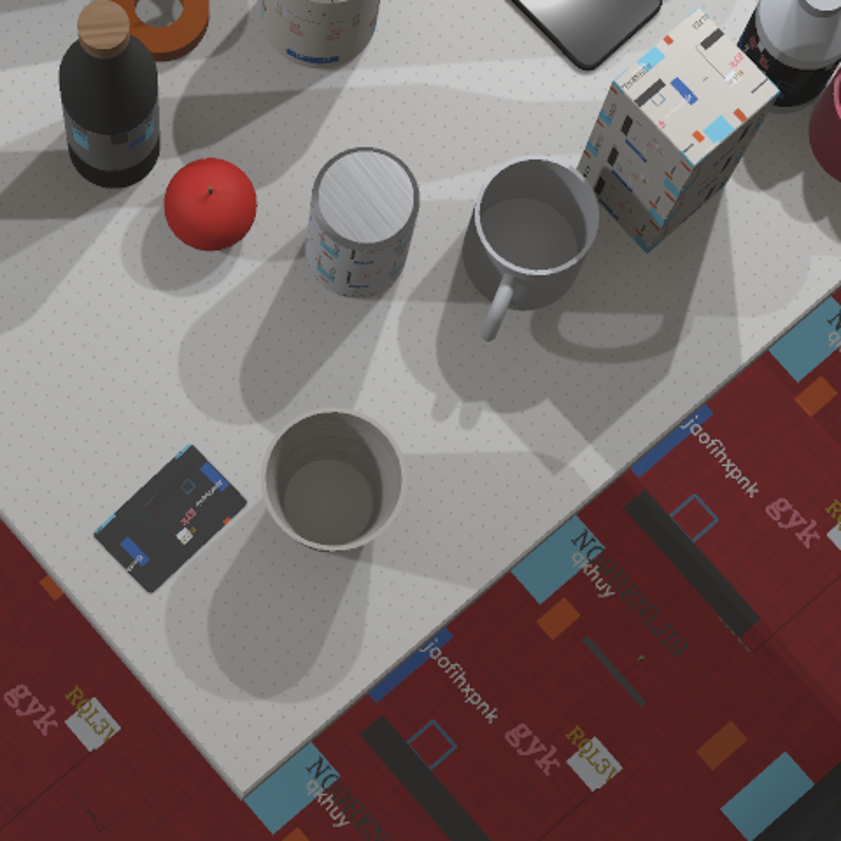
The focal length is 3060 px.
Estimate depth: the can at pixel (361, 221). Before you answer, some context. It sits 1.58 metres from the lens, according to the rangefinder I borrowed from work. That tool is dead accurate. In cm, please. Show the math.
Depth = 158.0 cm (your figure)
So the depth is 158.0 cm.
